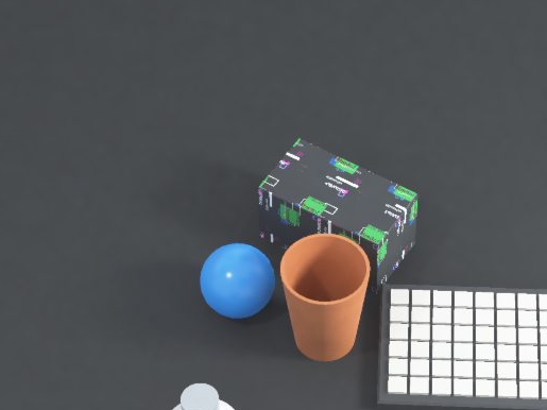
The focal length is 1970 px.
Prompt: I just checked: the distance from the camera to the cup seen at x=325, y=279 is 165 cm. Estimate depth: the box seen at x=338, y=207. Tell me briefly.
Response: Depth: 167 cm.

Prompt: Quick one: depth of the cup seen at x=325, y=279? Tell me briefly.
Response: Depth: 165 cm.

